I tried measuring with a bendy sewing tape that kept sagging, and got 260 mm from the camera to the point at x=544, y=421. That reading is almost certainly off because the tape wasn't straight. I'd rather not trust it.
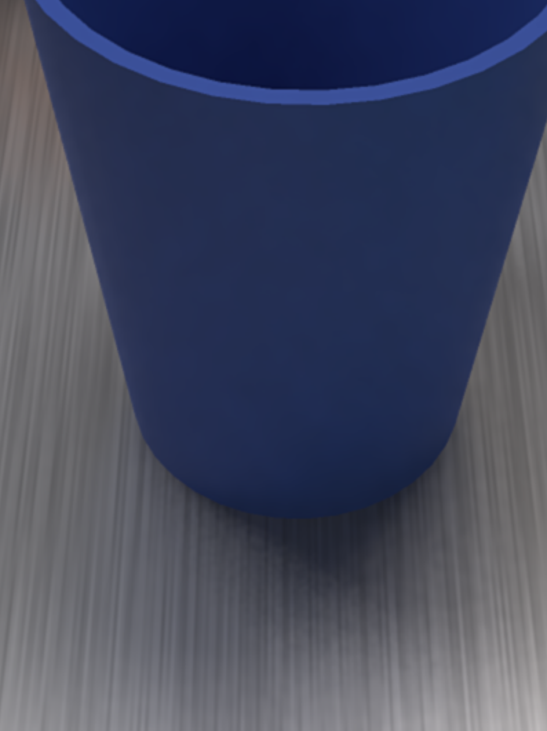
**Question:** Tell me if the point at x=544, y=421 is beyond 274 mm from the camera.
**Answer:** yes

